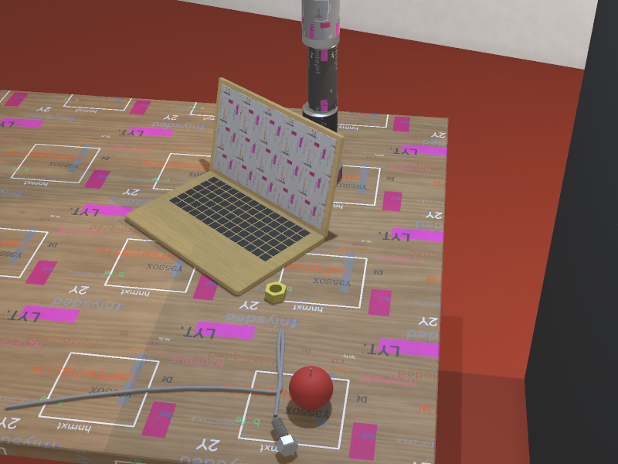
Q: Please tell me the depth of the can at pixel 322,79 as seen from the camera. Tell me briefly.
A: Estimated at 1.6 m.
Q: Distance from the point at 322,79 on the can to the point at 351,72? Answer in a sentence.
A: I'd say 2.27 m.
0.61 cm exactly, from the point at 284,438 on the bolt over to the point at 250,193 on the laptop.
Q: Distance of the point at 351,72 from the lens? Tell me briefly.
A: Estimated at 3.83 m.
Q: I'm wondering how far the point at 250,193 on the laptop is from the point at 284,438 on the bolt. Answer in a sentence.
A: About 0.61 m, going by the photo. Is 0.61 cm a typo?
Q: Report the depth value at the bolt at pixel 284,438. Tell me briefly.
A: About 1.21 m from the camera.
